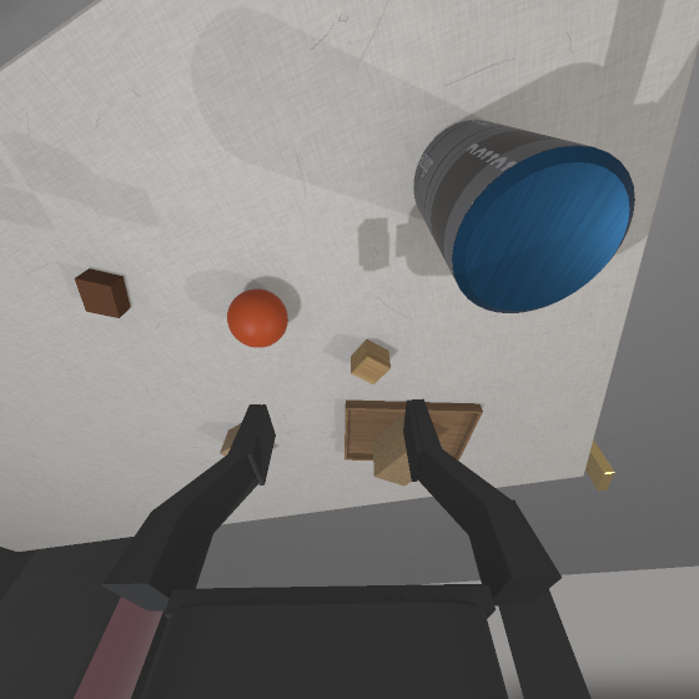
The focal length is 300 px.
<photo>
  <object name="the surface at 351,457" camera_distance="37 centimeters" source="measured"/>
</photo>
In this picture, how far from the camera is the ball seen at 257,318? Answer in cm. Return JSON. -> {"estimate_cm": 20.2}
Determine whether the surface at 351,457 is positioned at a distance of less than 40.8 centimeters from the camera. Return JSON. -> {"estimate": true}
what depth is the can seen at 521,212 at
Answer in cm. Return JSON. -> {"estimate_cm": 9.4}
